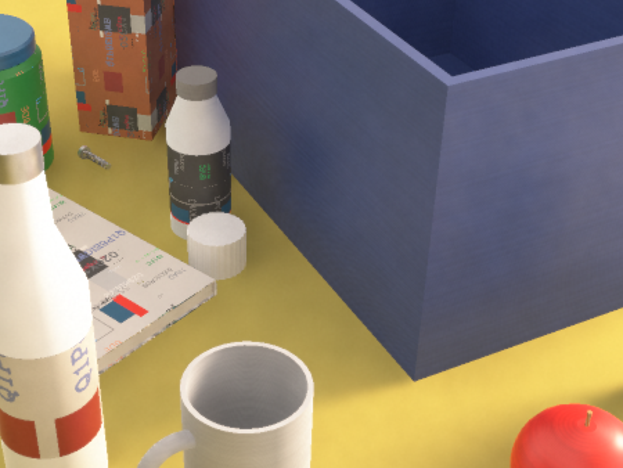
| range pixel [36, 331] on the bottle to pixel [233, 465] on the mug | 12.3 centimetres. |
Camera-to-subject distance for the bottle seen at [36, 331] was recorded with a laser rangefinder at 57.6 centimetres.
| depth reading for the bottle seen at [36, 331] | 57.6 centimetres. |
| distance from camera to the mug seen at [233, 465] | 57.7 centimetres. |
